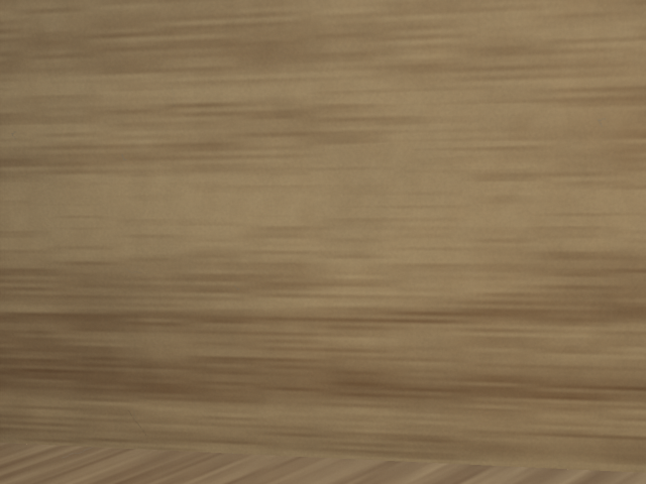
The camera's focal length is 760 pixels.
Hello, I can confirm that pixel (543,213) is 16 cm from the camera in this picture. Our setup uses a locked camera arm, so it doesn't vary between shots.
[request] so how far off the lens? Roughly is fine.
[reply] 16 cm
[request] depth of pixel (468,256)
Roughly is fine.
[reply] roughly 17 cm
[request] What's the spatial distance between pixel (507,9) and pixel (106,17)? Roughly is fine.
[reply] roughly 8 cm
